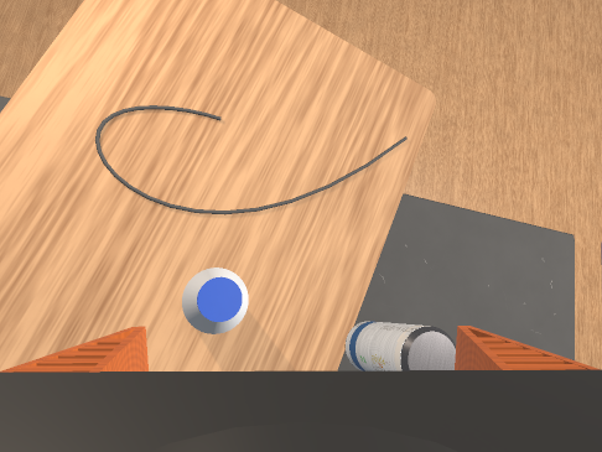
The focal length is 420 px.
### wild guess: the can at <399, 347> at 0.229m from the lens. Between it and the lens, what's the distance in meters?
0.341m

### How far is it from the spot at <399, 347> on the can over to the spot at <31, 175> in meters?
0.378m

